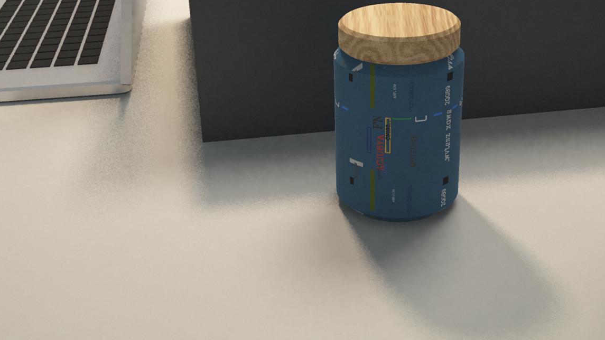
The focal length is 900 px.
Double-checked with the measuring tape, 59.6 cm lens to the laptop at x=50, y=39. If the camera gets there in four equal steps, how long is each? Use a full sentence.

It works out to 14.9 cm.

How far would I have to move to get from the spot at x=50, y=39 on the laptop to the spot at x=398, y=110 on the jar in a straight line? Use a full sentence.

Measured in 3D, the distance from the spot at x=50, y=39 on the laptop to the spot at x=398, y=110 on the jar is 32 cm.

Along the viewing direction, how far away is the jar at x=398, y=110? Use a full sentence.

Relative to the camera, the jar at x=398, y=110 sits at a depth of 35.7 cm.

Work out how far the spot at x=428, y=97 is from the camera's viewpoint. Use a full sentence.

In camera coordinates, the spot at x=428, y=97 has a depth of 35.7 cm.

